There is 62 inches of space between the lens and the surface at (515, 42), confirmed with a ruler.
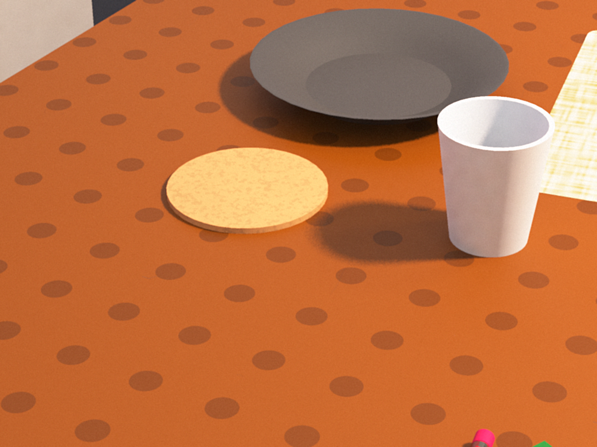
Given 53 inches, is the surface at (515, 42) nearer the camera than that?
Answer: no
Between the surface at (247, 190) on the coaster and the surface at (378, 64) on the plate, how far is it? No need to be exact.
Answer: ~11 inches
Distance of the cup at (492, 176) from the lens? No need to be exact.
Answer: ~46 inches
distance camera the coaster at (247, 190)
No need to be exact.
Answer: ~52 inches
